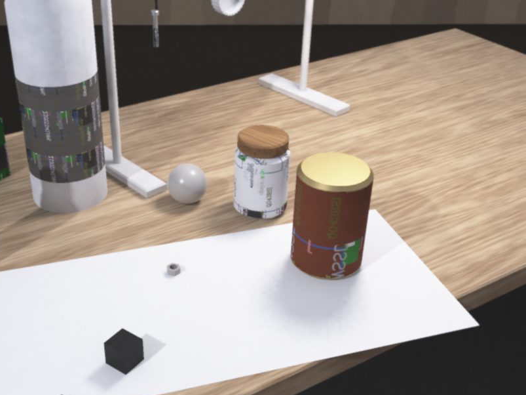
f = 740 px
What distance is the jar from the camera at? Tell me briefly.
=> About 79.6 centimeters from the camera.
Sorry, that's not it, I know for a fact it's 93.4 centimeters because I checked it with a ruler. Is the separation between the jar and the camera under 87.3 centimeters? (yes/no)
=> No.
